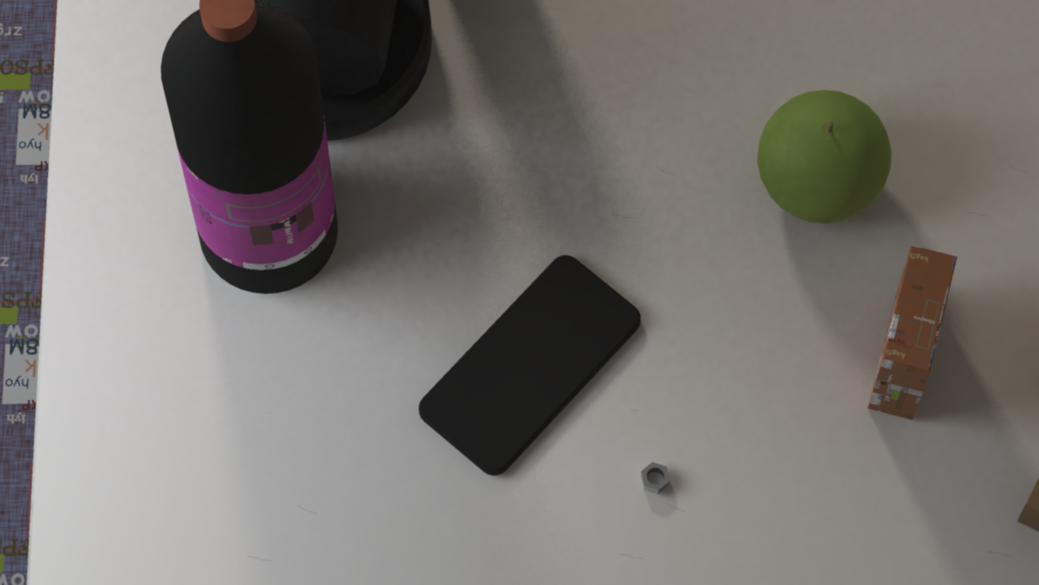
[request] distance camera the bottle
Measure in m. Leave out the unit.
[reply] 1.76
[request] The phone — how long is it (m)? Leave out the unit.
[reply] 0.14
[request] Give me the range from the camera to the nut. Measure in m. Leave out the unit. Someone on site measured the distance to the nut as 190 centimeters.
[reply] 1.9
